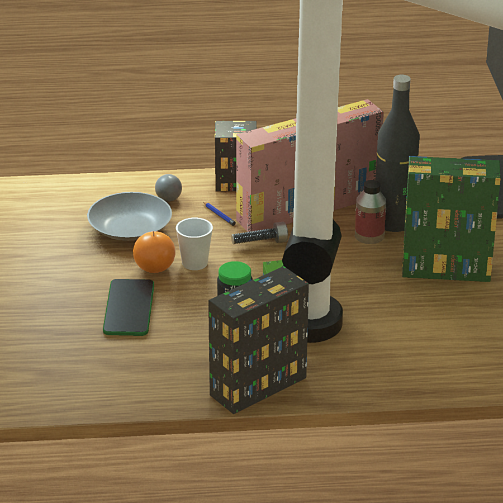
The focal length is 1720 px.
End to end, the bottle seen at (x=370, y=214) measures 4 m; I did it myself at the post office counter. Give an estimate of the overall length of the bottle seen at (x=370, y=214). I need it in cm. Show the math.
4 m can't be right, so I'll go by the picture.
Distance from the camera: about 313.3 cm
Opposite edges: (369, 244), (372, 180)
Size in the image = sqrt((372 - 369)^2 + (244 - 180)^2) = 64 px
Real size = distance from the camera * size in the image / focal length = 313.3 * 64 / 1720 = 11.7 cm
